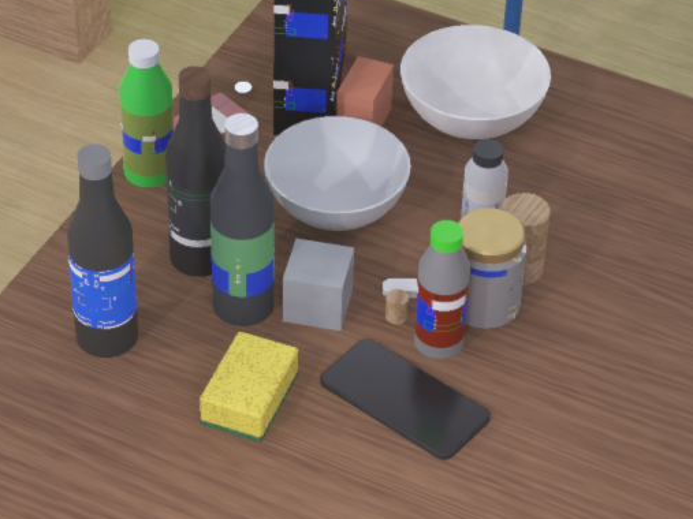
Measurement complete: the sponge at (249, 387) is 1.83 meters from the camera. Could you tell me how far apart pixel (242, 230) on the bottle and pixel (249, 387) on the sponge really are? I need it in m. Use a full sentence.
A straight line from pixel (242, 230) on the bottle to pixel (249, 387) on the sponge would be 0.13 m long.

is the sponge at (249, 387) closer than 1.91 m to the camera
yes

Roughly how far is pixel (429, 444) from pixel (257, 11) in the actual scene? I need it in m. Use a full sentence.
Taking depth into account, pixel (429, 444) and pixel (257, 11) are 0.6 m apart.

